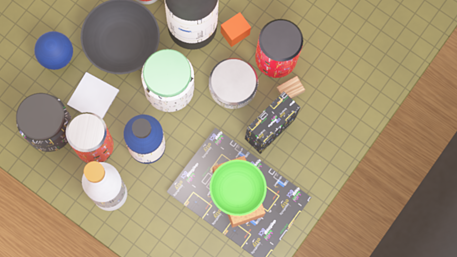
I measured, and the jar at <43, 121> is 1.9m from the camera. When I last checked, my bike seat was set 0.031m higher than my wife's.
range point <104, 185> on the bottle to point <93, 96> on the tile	0.32m
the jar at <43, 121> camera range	1.9m
